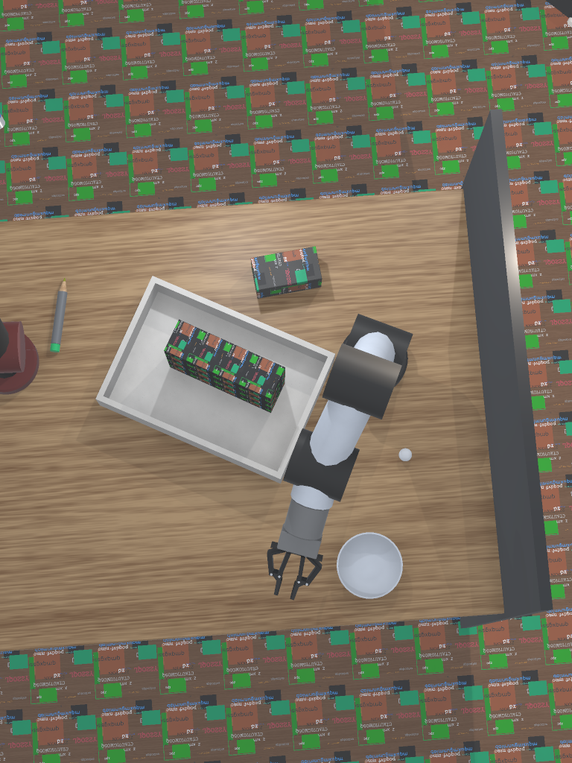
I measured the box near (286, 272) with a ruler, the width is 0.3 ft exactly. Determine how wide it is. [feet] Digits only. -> 0.3
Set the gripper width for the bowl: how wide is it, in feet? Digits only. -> 0.5
